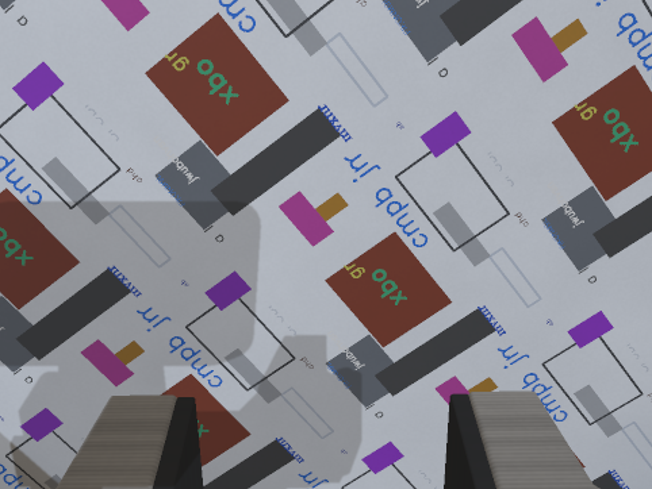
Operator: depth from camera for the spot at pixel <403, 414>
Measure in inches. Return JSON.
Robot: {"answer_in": 8.9}
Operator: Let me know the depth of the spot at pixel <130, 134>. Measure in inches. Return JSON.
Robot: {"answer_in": 7.5}
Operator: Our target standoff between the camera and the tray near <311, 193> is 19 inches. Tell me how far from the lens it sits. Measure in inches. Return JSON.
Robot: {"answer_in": 7.8}
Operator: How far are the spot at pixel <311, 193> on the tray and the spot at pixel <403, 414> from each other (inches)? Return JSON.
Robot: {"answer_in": 2.9}
